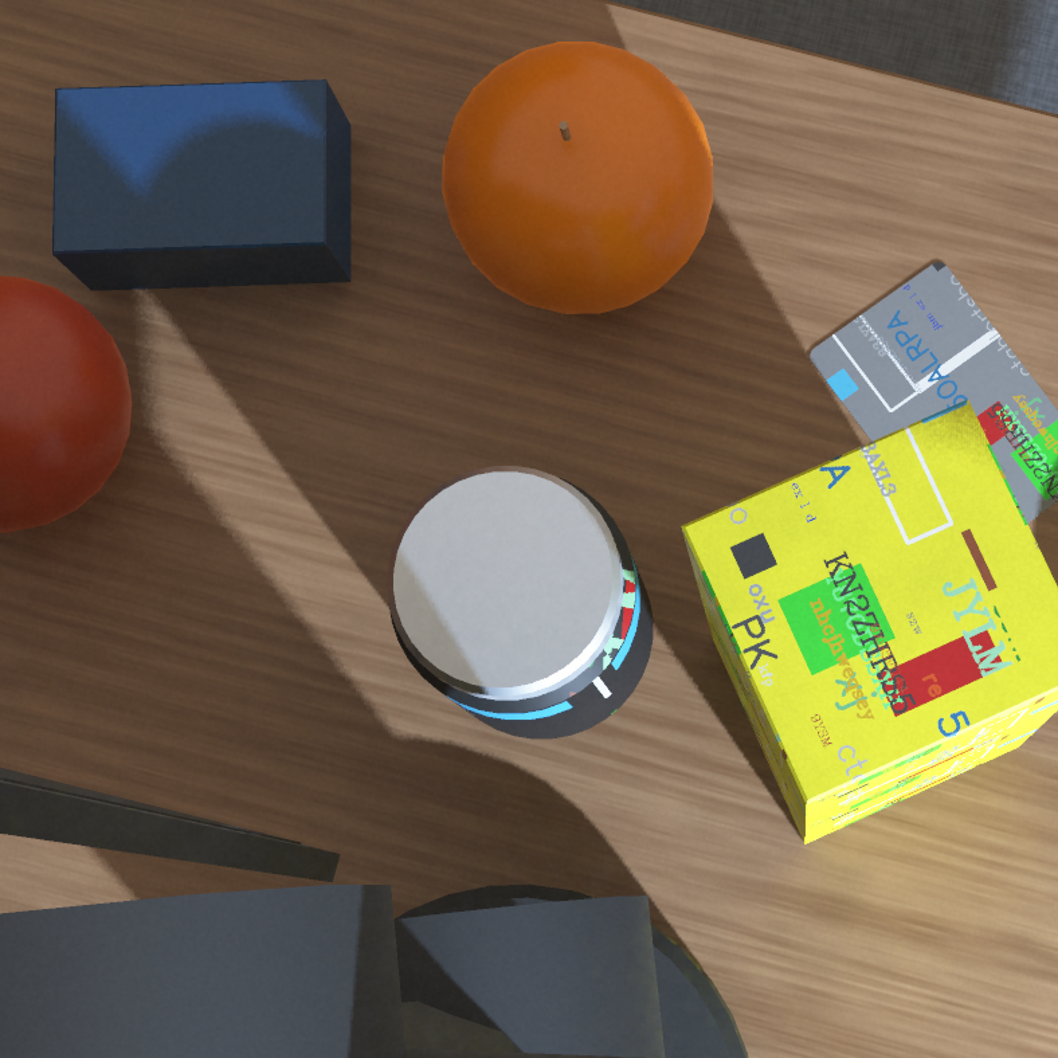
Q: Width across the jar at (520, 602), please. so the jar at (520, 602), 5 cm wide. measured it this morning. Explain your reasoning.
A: Physical size = 5.0 cm (as stated)
So the width is 5.0 cm.
